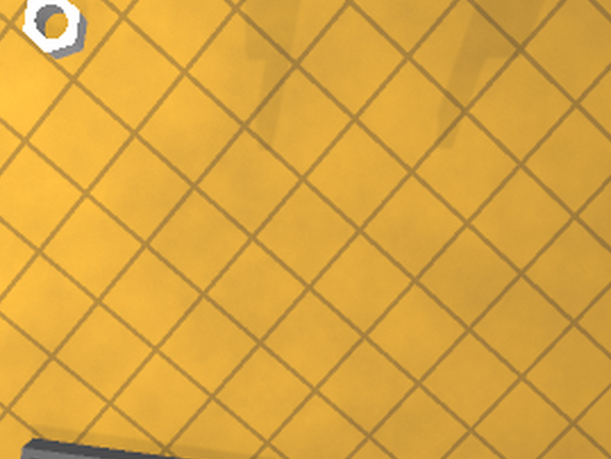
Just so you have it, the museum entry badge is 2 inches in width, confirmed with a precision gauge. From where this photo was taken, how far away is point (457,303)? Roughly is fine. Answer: 14 inches
